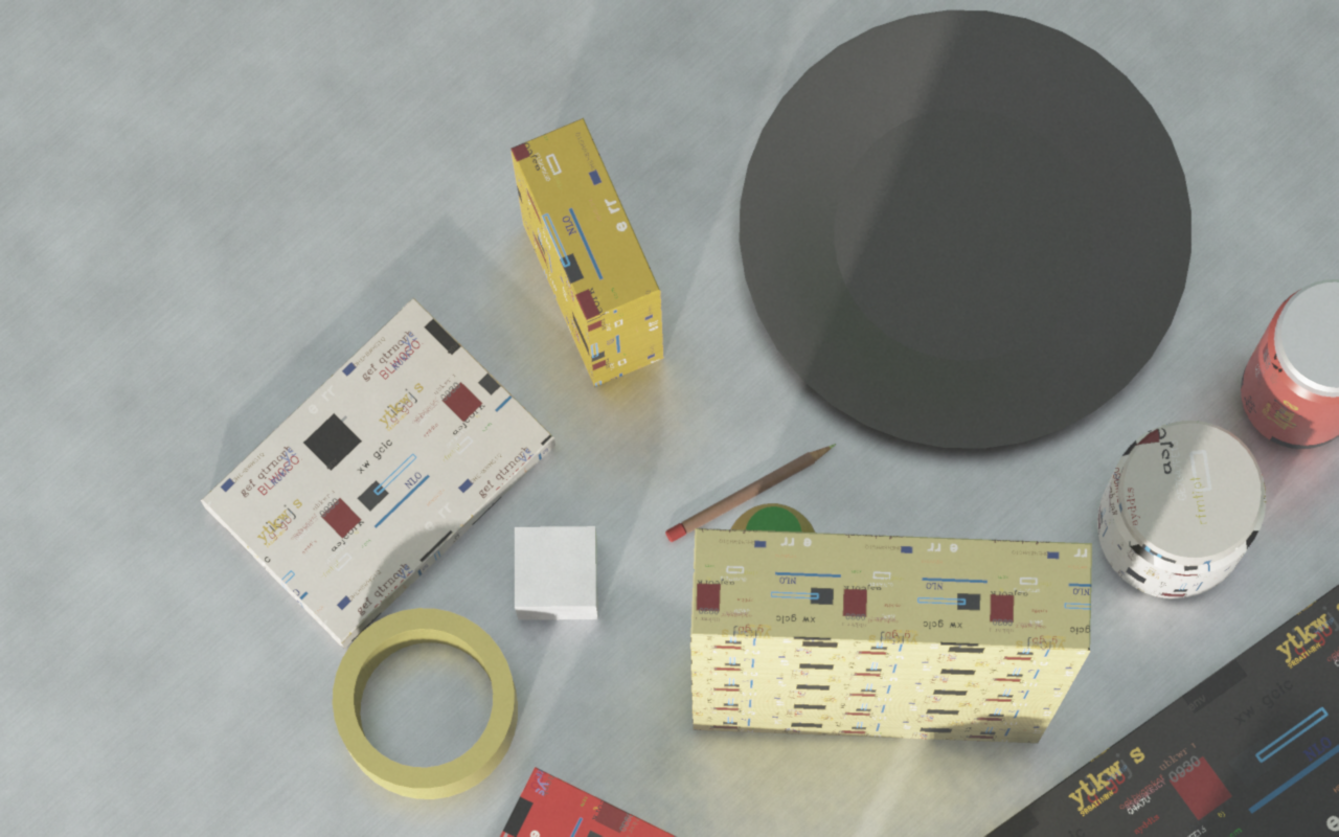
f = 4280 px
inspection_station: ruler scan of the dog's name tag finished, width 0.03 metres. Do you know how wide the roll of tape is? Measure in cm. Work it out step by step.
Distance ≈ 232.5 cm
Edges: (339, 732), (511, 675)
Size in pixels = √((511 - 339)² + (732 - 675)²) = 181 px
Physical size = distance × size in pixels / focal length = 232.5 × 181 / 4280 = 9.8 cm
